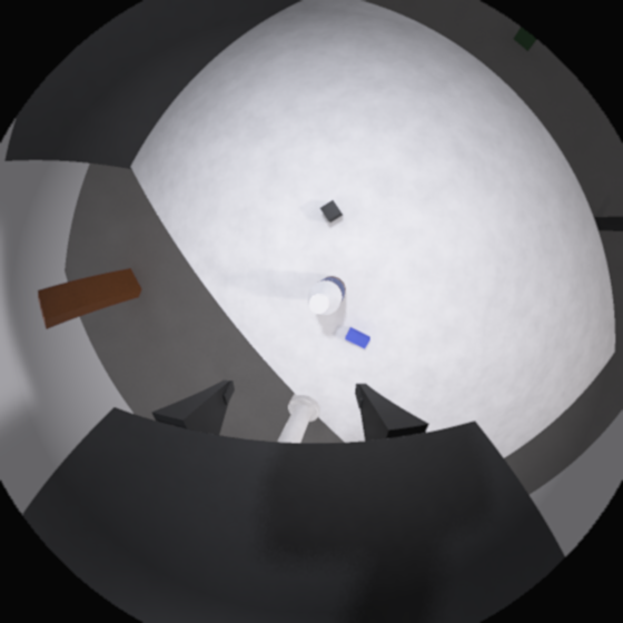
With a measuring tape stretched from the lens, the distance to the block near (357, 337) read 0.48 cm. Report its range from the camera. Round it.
0.48 cm can't be right. It looks like about 0.48 metres.
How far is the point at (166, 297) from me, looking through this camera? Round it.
~1.76 metres
